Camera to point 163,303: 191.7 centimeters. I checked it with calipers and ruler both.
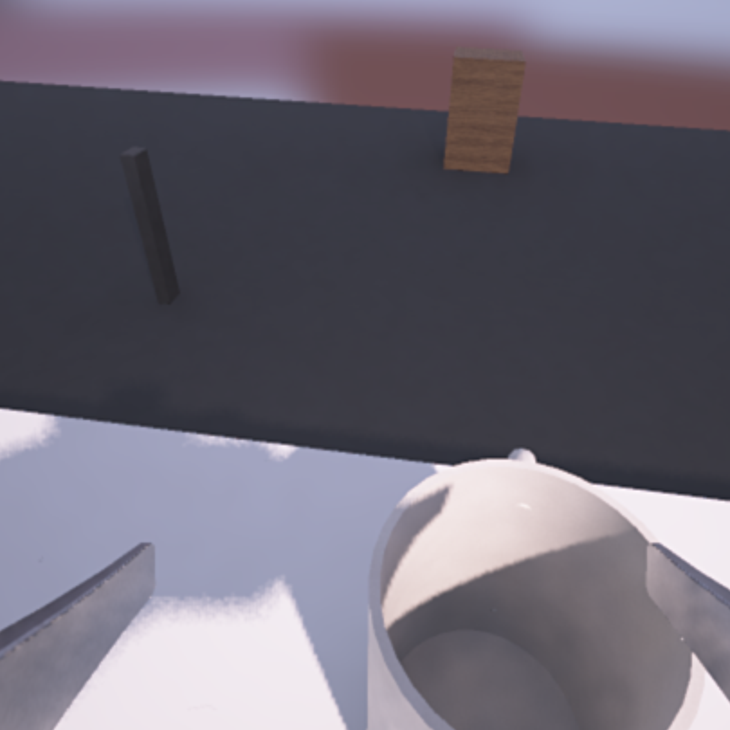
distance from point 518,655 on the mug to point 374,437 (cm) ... 119.2
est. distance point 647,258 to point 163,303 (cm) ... 194.6
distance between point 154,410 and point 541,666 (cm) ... 143
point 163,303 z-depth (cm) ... 191.7
